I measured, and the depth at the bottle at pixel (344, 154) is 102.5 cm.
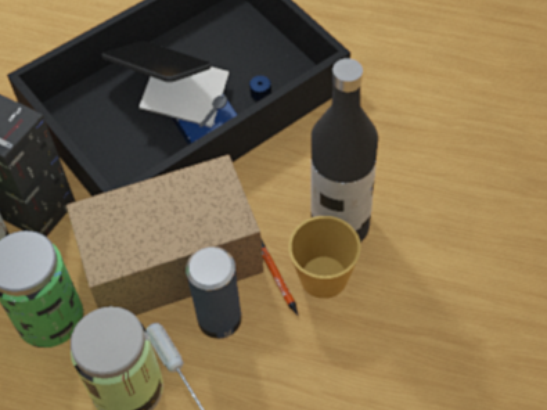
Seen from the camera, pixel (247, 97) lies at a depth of 132.2 cm.
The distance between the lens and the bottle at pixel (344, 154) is 102.5 cm.
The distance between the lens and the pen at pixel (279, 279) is 115.8 cm.
